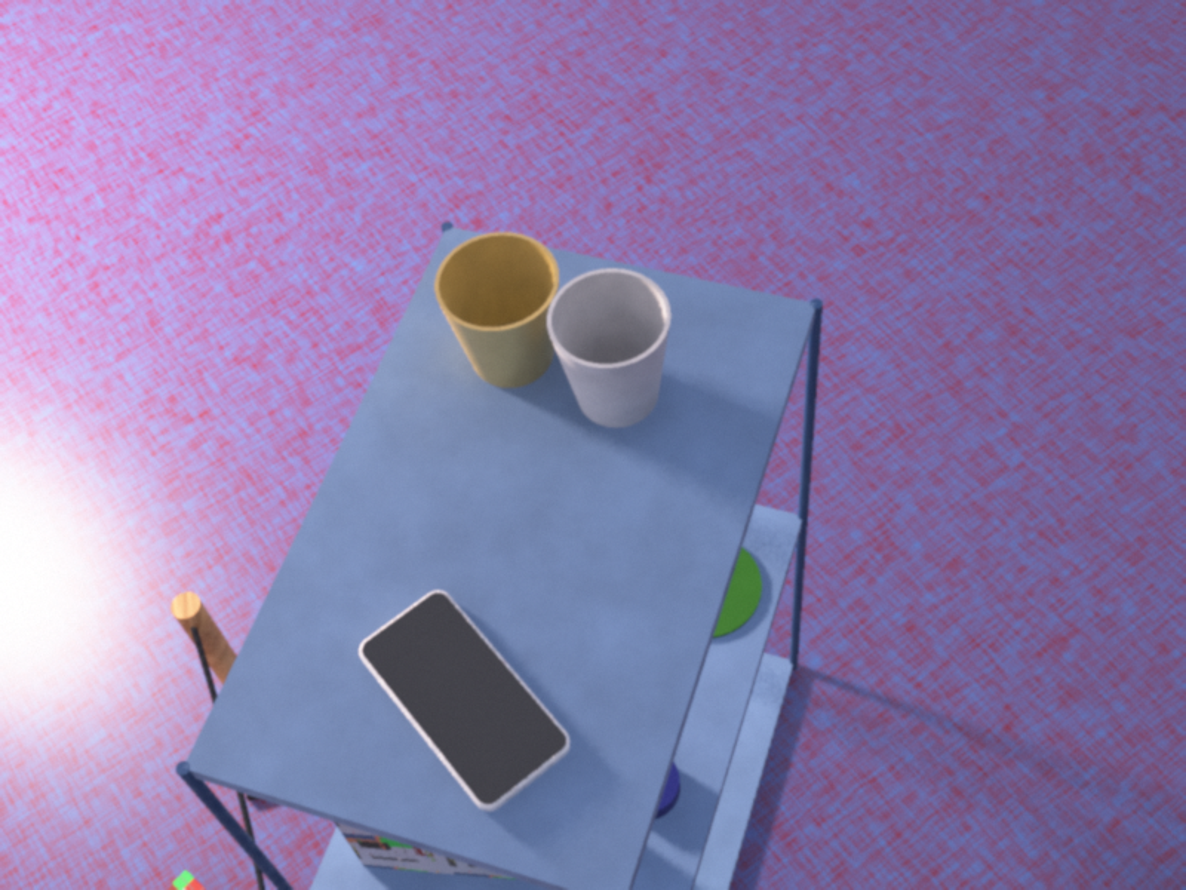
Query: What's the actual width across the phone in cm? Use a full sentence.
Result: The span of the phone from edge to edge is 7.1 cm.
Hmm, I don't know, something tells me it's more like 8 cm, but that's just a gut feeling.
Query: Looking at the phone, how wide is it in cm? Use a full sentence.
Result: Edge to edge, the phone spans 7.1 cm.
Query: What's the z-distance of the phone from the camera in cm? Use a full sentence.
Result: The camera is separated from the phone by 98.5 cm.
